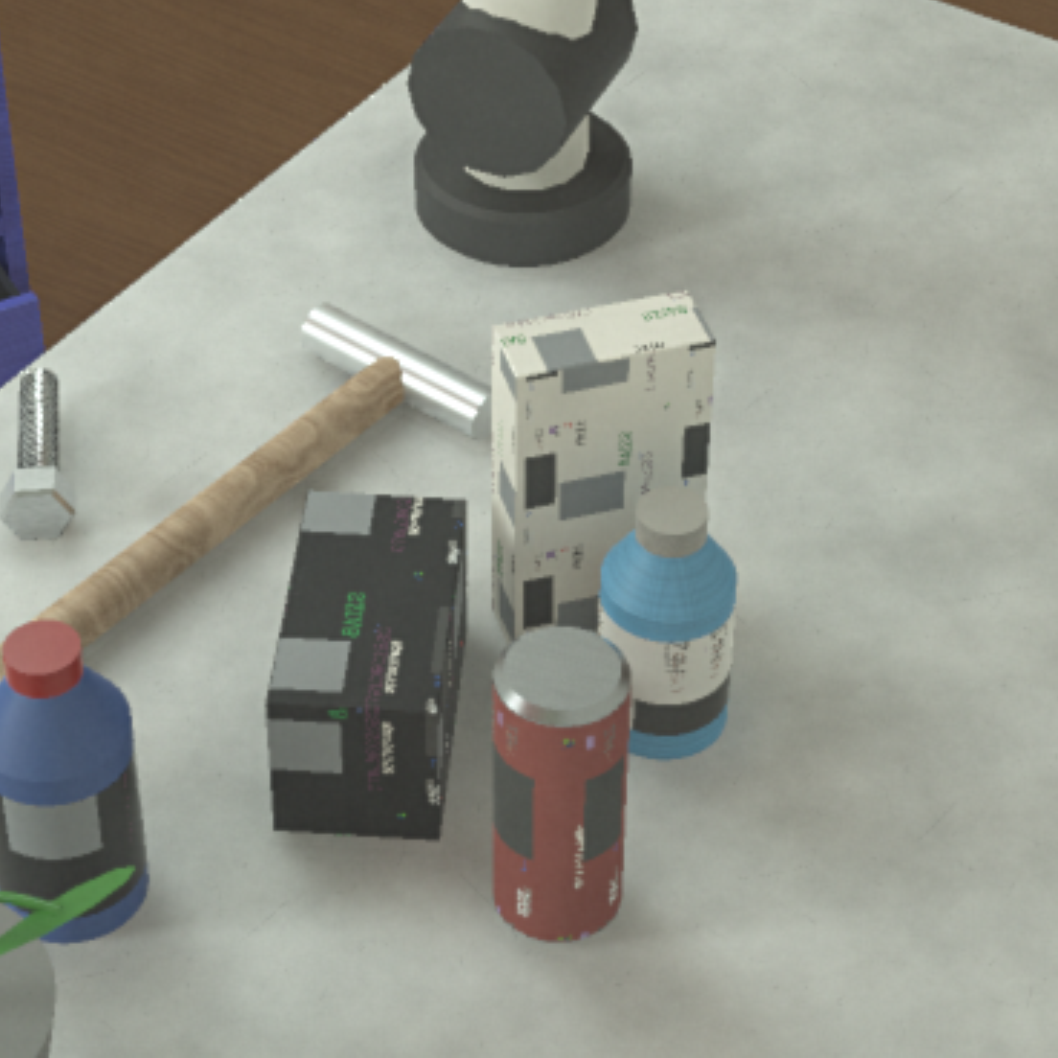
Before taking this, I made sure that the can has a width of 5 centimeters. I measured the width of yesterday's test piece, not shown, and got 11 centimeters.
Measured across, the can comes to 5 centimeters.
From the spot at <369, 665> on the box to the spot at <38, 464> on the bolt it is 25 centimeters.
